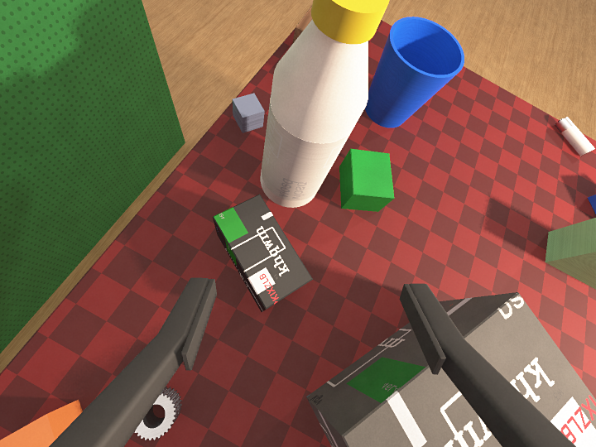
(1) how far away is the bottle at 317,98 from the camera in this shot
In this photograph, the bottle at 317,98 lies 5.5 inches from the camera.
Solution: 5.5 inches
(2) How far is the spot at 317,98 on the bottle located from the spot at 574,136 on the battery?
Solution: 15.4 inches
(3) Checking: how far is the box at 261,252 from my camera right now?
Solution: 7.5 inches
